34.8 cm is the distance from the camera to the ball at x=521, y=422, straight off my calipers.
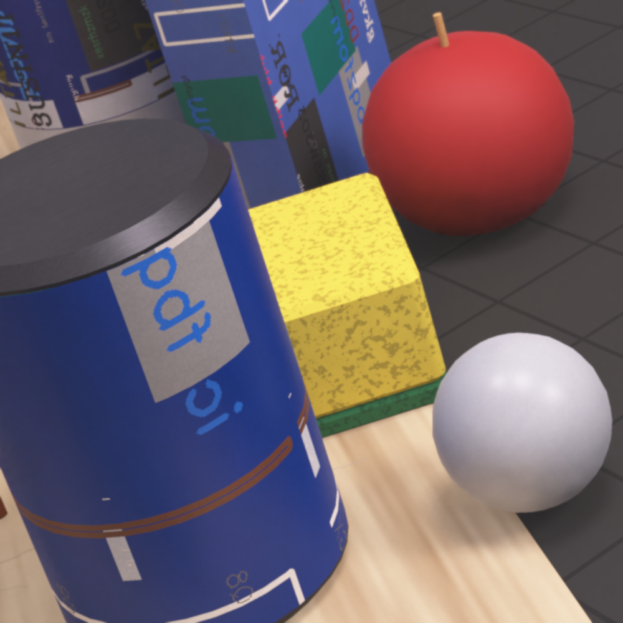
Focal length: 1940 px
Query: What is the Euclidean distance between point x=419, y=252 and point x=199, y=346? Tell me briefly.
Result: It comes to 15.3 cm.
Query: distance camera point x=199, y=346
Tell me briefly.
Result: 32.8 cm.
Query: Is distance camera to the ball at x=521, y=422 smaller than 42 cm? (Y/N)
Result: Y
